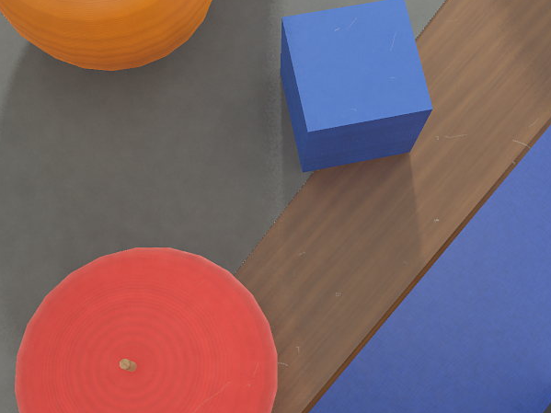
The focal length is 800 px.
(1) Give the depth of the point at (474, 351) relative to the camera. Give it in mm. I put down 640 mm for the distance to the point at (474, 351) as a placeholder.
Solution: 1144 mm
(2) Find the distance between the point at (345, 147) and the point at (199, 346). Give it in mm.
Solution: 95 mm
